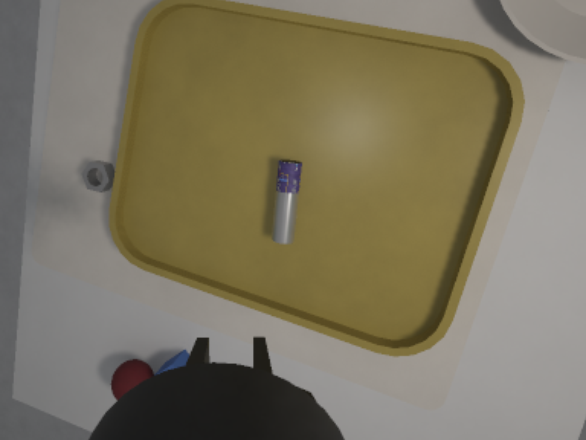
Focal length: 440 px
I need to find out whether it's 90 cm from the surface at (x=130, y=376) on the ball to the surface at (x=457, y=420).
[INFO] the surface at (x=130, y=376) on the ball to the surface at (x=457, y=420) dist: 27.7 cm.
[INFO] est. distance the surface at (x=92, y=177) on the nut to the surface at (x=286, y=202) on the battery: 18.7 cm.
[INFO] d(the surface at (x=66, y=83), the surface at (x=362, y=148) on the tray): 27.5 cm.
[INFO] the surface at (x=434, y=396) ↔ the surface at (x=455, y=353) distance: 4.1 cm.
